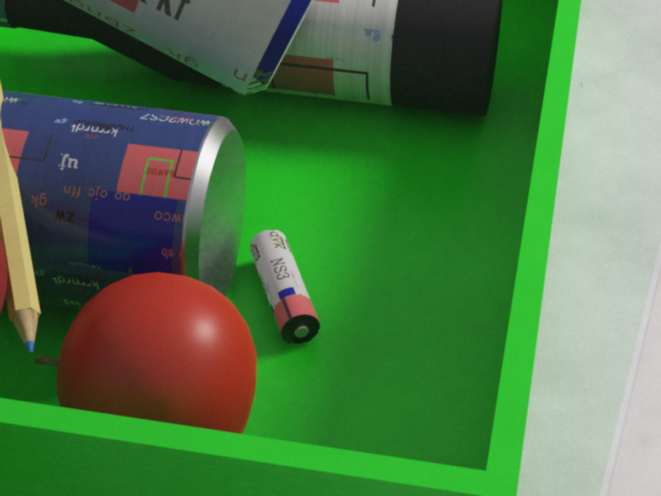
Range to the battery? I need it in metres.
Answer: 0.524 m
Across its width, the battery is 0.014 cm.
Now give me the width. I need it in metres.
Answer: 0.014 cm can't be right. It looks like about 0.014 m.
